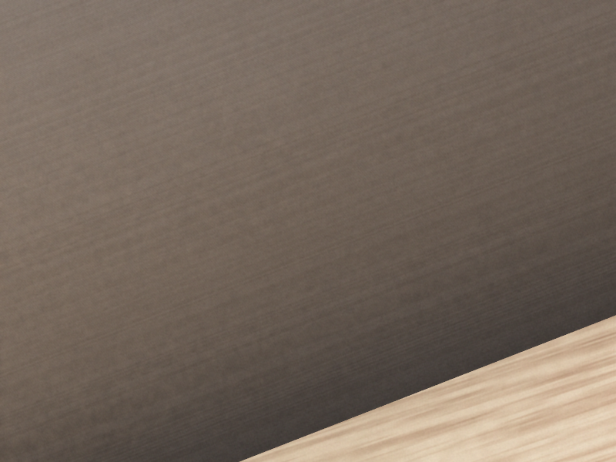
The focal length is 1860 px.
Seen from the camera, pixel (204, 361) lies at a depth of 58.7 centimeters.
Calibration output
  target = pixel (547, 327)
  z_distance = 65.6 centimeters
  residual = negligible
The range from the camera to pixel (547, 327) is 65.6 centimeters.
